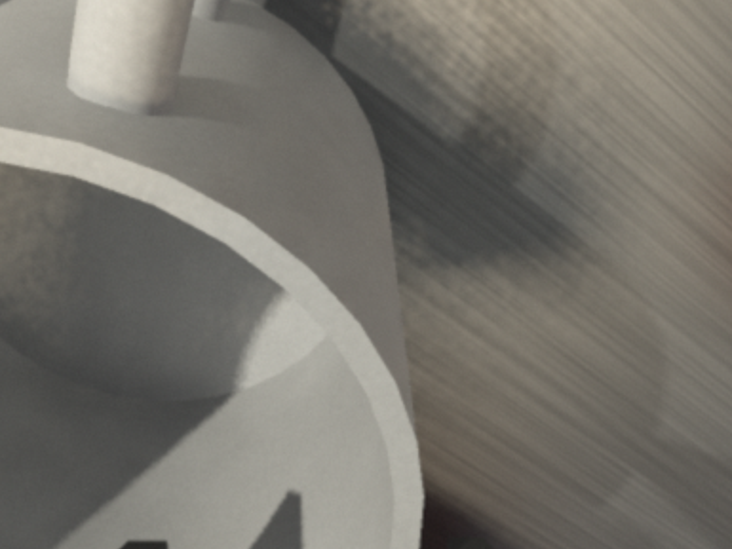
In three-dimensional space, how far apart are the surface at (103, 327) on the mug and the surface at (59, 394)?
0.6 in
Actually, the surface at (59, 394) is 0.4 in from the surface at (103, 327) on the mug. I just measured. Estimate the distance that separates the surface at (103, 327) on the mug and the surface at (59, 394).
0.4 in
